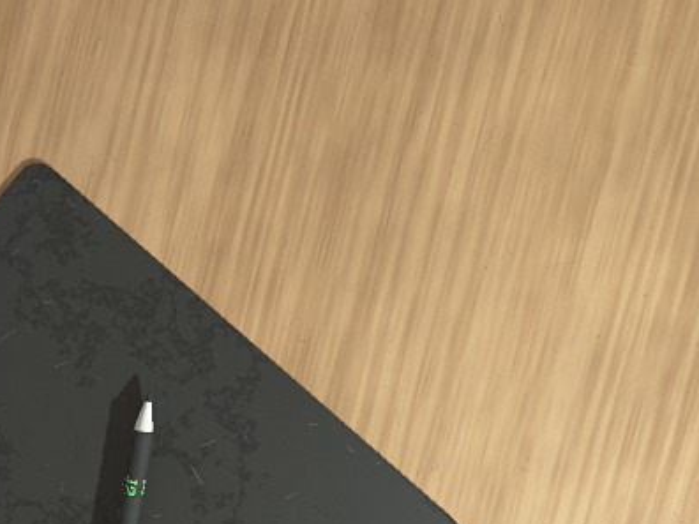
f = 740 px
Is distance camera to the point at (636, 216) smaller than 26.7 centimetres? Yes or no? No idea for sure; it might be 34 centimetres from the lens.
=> no
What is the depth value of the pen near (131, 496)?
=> 35.2 centimetres
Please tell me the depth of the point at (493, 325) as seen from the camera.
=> 38.1 centimetres
